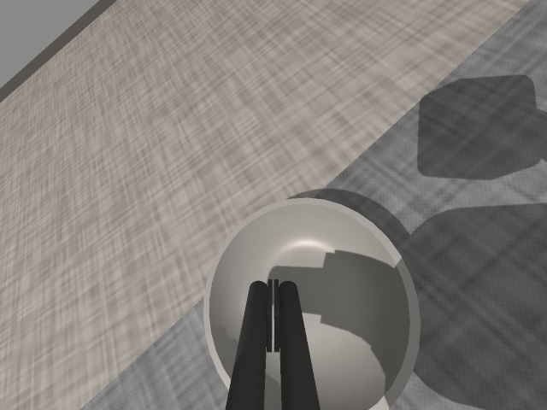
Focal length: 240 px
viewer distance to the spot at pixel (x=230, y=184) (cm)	15.1
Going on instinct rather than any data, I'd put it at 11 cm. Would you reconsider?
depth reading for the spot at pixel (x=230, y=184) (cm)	15.1
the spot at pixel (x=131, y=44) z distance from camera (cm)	27
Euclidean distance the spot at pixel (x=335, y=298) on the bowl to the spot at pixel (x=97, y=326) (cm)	15.1
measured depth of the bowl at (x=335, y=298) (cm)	10.4
